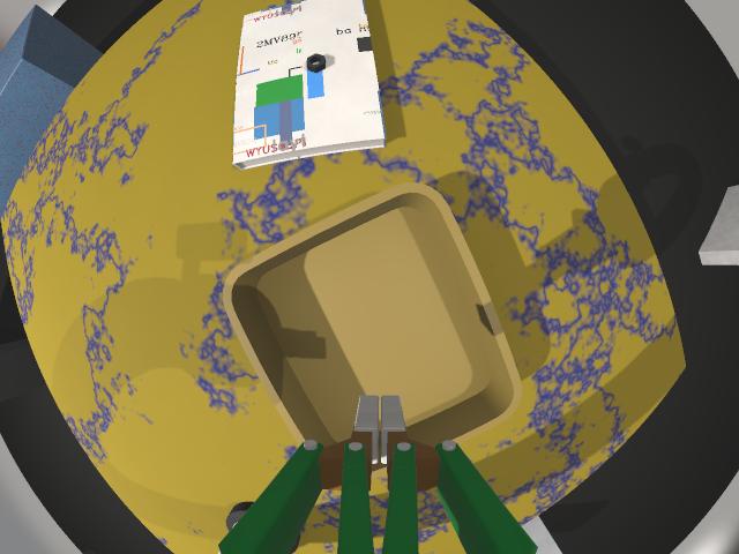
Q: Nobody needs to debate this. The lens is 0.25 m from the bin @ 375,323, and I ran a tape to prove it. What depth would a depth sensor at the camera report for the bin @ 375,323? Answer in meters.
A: 0.25 m
